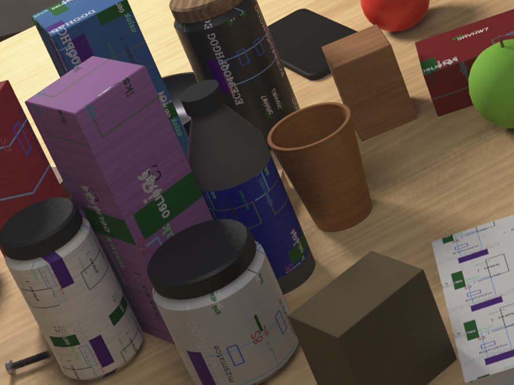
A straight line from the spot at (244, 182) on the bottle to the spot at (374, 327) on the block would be 7.7 in long.
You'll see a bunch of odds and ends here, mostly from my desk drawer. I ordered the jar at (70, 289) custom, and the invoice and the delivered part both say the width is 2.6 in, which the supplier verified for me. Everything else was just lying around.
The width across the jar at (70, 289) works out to 2.6 in.
